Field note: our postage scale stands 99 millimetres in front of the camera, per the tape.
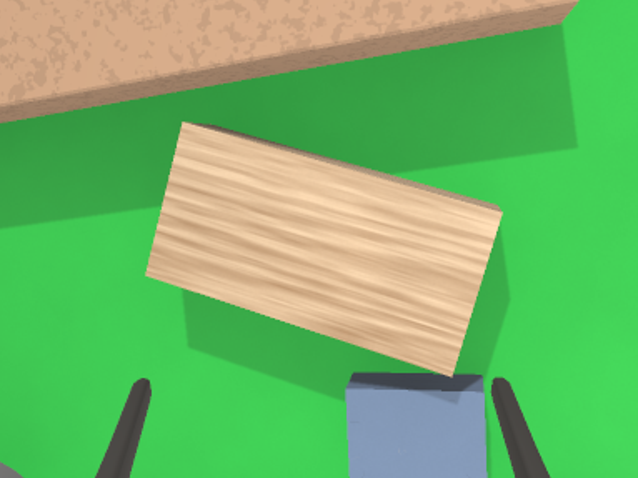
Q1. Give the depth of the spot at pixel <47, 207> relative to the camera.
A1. 237 millimetres

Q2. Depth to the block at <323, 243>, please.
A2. 194 millimetres

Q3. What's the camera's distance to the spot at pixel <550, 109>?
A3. 203 millimetres

